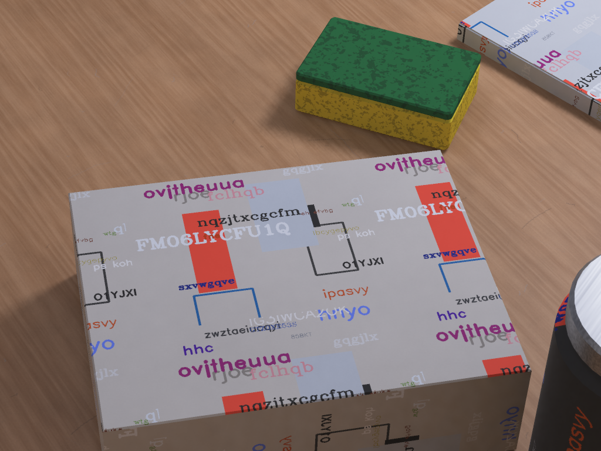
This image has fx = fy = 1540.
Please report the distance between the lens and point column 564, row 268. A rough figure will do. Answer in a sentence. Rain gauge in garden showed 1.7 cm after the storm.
It's 87 cm away.

